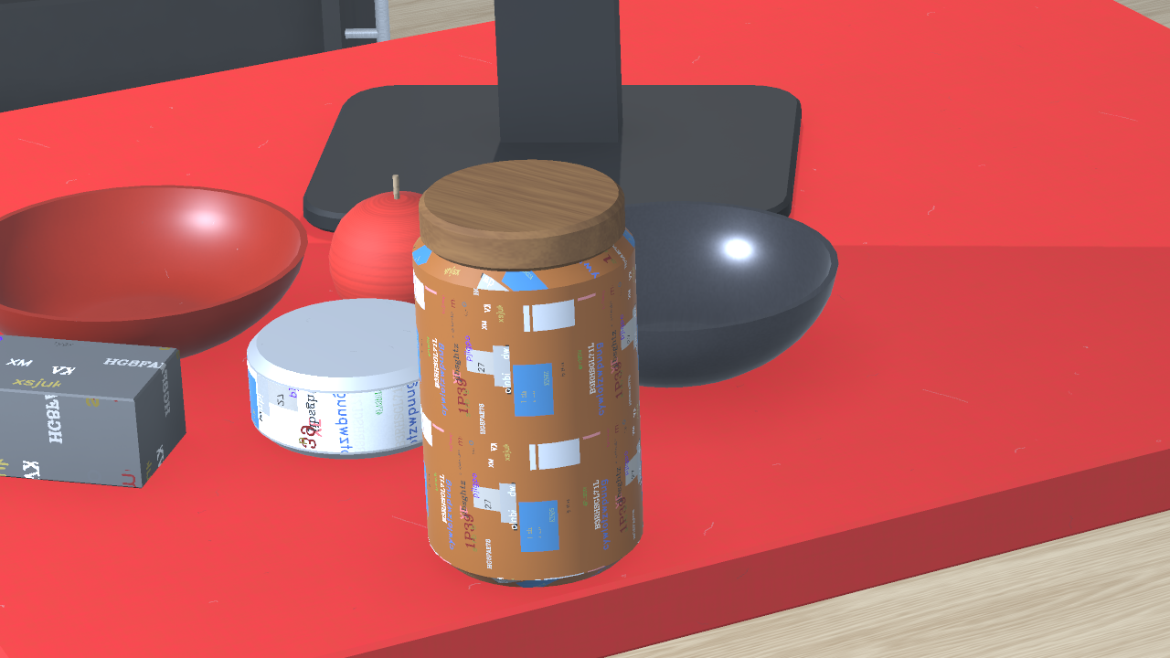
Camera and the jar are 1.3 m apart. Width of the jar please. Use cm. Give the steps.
Distance = 130.0 cm (from the question)
Endpoints: (419, 377), (638, 370)
Span in the image = √((638 - 419)² + (377 - 370)²) = 219 px
Focal length ≈ 3750 px
True span = distance · span in the image / focal length = 130.0 · 219 / 3750 = 7.6 cm
